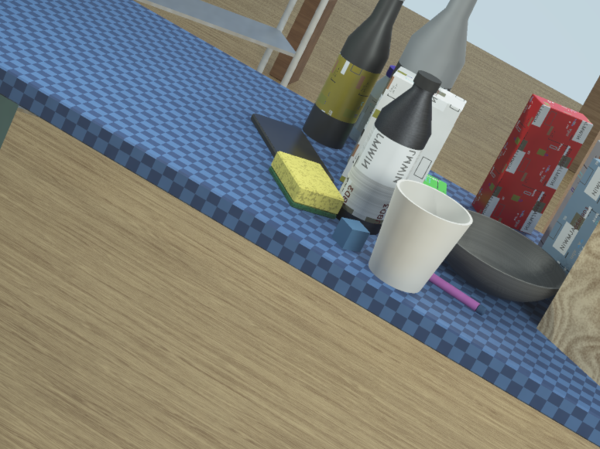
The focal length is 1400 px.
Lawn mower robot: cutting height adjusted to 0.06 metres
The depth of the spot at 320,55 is 4.84 metres.
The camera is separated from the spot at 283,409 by 2.48 metres.
